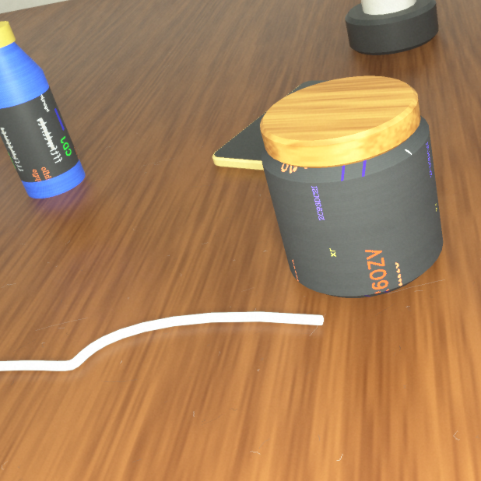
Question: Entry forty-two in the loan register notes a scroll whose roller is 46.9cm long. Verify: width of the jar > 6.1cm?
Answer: yes

